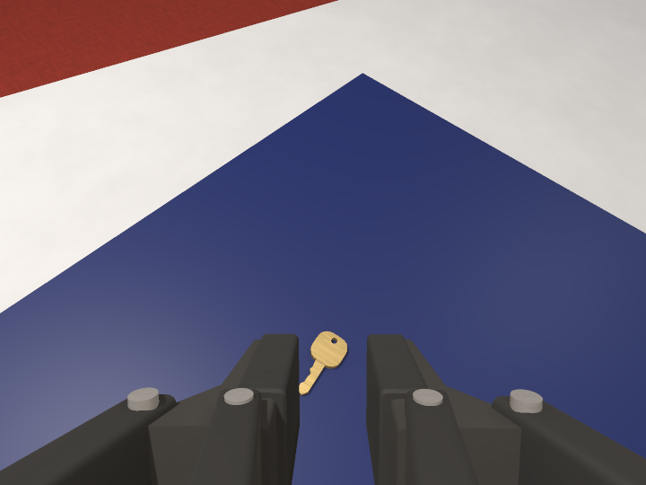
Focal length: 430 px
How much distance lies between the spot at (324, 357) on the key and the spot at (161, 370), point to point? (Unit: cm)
Around 9.6 centimeters

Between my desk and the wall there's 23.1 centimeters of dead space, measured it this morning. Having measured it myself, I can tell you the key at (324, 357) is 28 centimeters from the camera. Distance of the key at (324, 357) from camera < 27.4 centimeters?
Nope

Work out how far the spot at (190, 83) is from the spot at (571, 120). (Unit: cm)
Around 41.3 centimeters

